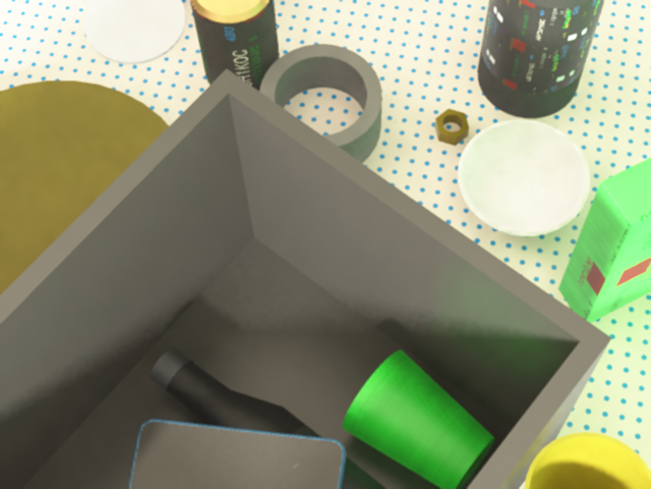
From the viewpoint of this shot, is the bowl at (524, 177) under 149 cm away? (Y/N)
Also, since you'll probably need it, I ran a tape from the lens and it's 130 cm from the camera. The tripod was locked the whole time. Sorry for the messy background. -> Y
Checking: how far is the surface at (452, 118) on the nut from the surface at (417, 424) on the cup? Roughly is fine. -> 39 cm
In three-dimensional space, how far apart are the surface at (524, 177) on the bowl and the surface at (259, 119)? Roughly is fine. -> 40 cm
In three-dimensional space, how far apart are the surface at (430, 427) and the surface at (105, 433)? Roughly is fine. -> 33 cm
